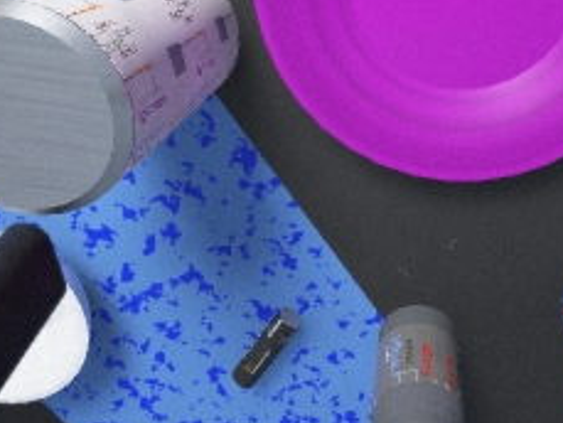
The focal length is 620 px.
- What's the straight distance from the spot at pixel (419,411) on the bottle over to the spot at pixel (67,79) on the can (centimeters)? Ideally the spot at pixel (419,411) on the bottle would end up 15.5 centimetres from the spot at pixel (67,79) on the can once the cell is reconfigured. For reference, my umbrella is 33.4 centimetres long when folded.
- About 19.7 centimetres.
